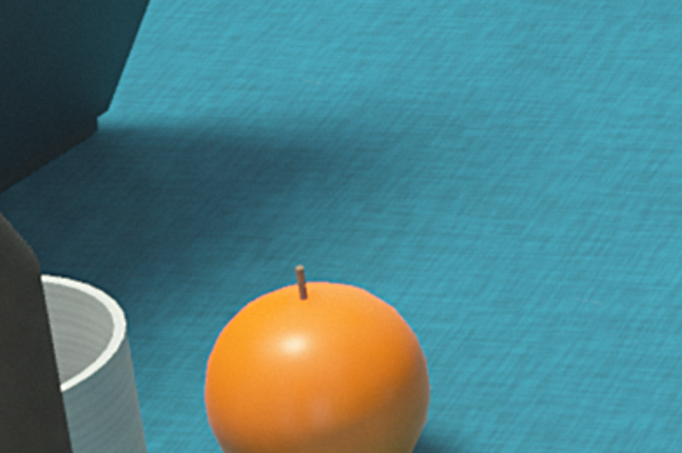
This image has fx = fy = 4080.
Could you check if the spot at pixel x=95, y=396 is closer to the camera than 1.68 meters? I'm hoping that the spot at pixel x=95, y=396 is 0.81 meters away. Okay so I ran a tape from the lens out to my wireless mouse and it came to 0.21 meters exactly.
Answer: Yes
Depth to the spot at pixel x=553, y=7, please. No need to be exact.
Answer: 1.55 meters
